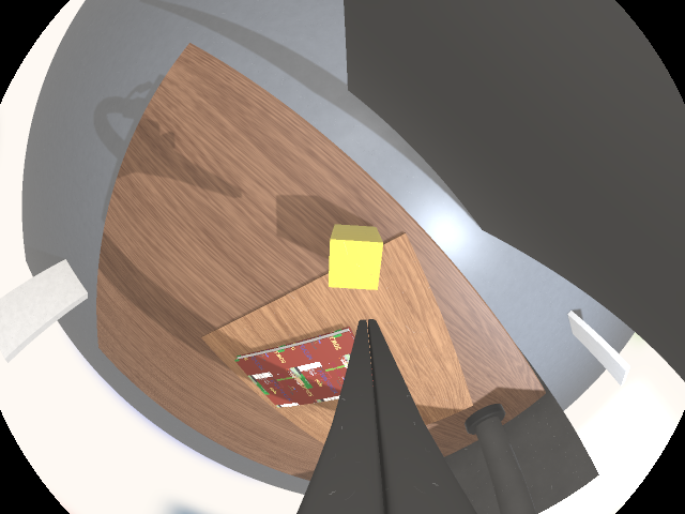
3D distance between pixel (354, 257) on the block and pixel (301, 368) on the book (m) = 0.189
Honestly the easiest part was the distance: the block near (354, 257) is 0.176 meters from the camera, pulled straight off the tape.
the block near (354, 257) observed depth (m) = 0.176
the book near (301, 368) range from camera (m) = 0.278
